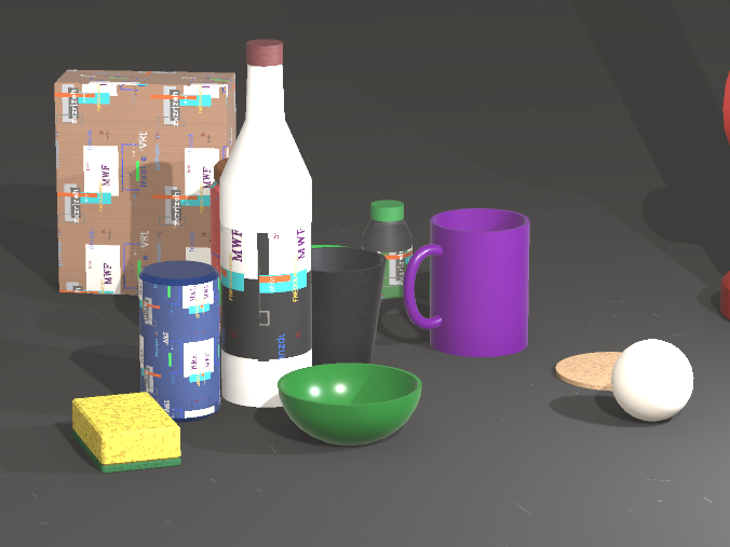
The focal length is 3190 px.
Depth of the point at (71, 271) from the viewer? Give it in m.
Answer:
2.99
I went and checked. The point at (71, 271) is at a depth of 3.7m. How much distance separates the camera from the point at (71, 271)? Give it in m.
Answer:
3.7
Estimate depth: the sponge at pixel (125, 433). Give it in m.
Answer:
3.08
